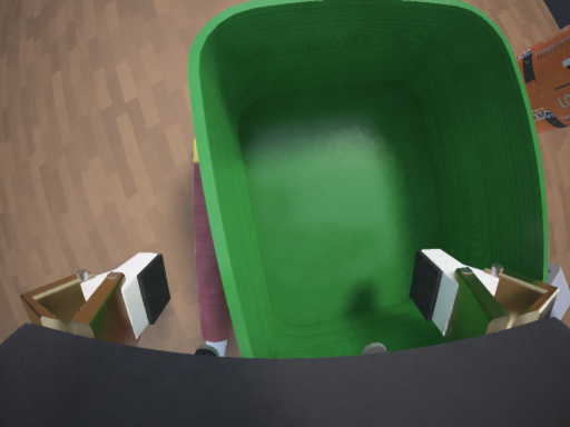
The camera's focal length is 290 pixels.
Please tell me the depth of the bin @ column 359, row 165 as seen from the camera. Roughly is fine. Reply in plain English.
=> That's 16 cm.
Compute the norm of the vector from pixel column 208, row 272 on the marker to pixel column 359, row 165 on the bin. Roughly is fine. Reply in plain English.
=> About 10 cm apart.
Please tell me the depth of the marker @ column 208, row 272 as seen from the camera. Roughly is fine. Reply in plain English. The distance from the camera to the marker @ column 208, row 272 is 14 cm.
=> It's 14 cm.
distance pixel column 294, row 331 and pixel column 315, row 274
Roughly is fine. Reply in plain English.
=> It comes to 3 cm.
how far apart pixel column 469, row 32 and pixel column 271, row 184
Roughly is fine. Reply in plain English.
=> I get 12 cm.
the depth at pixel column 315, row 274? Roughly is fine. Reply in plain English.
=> That's 15 cm.
